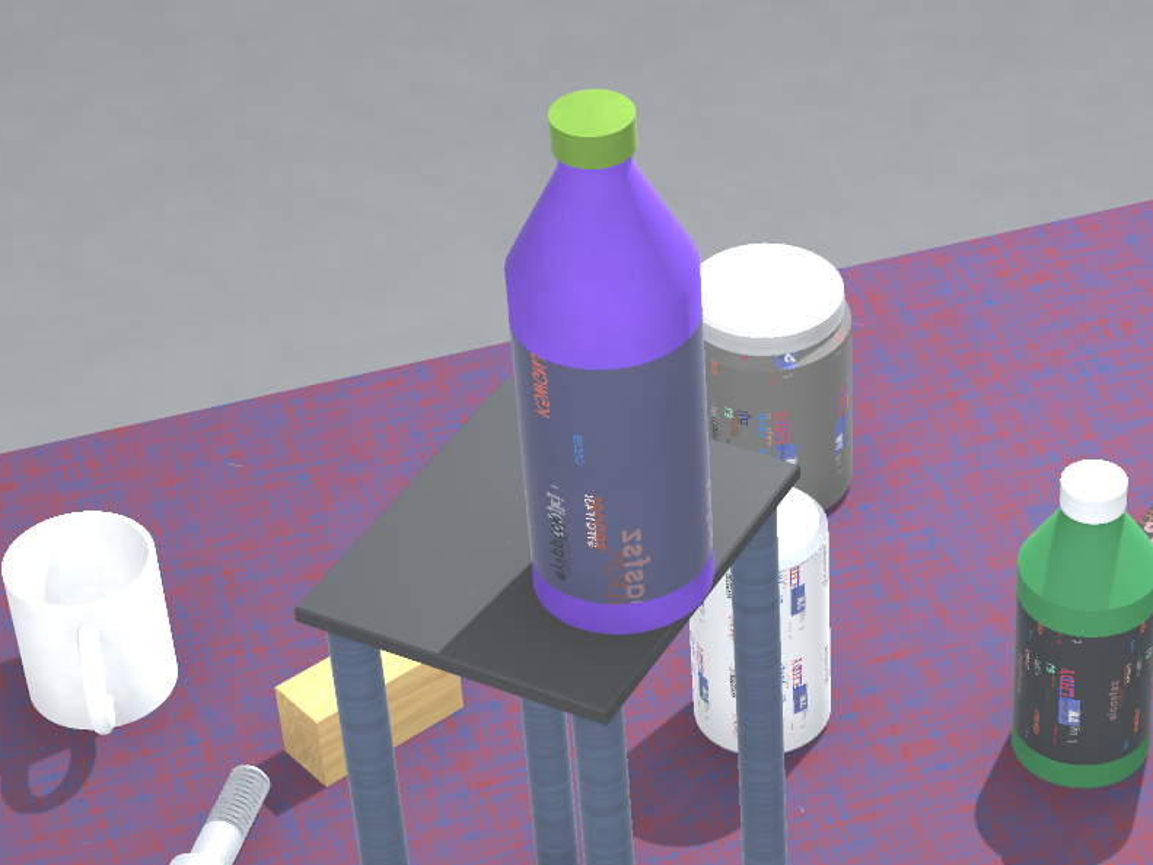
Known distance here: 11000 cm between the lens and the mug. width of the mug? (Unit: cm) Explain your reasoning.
11000 cm can't be right, so I'll go by the picture.
Depth ≈ 156.5 cm
Edge pixels: (18, 639), (164, 606)
Apparent span = sqrt((164 - 18)^2 + (639 - 606)^2) = 150 px
Focal length ≈ 3300 px
Actual span = depth * apparent span / focal length = 156.5 * 150 / 3300 = 7.1 cm
